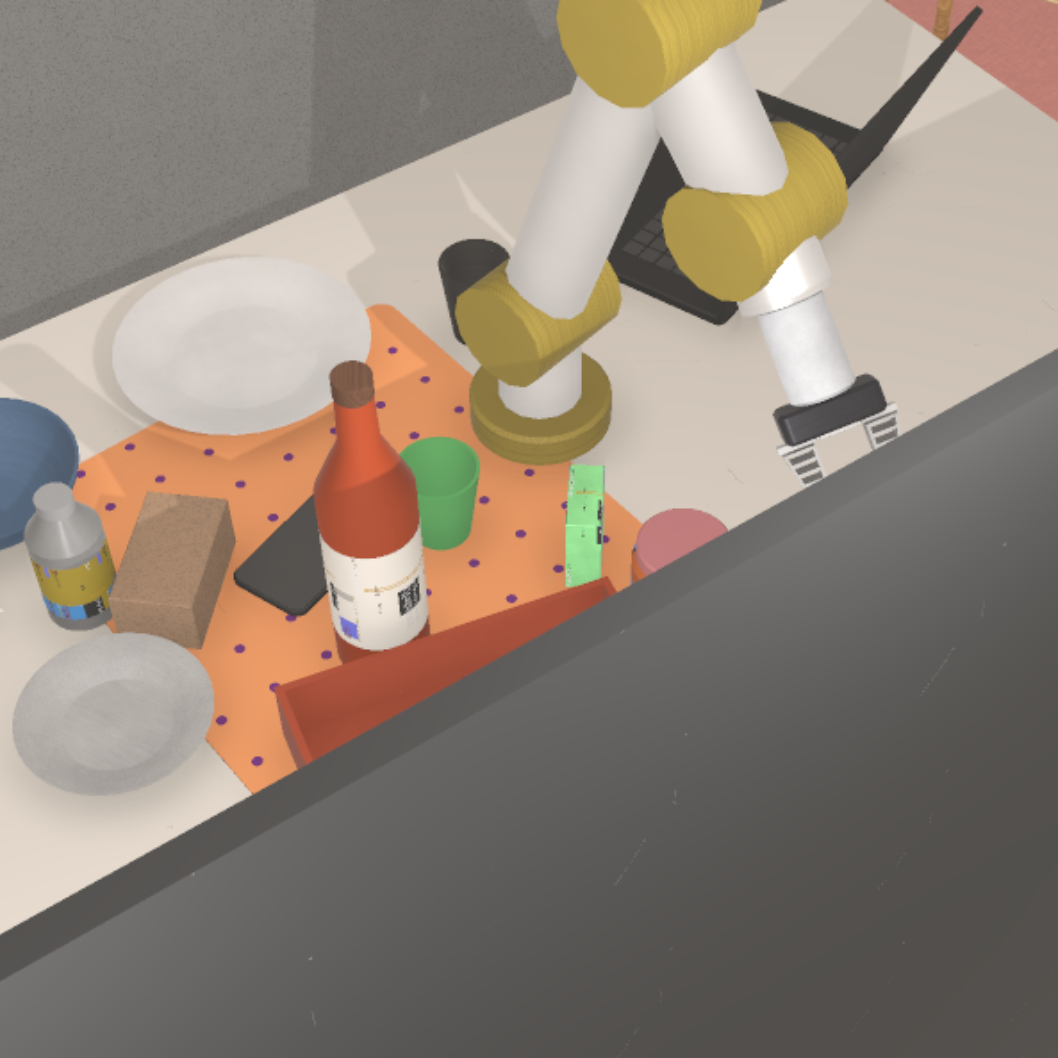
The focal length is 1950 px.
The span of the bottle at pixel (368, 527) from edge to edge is 0.07 metres.
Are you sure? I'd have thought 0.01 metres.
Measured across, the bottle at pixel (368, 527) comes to 0.07 metres.
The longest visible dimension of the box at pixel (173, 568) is 0.12 metres.
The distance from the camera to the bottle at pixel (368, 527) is 1.41 metres.
